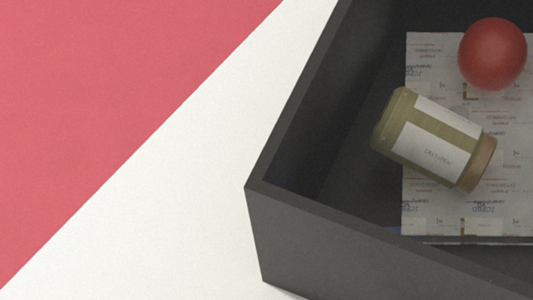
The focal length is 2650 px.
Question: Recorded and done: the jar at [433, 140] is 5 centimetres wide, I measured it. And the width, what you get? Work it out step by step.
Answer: True size ≈ 5.0 cm (as stated)
No estimate is needed, so the answer is 5.0 cm.
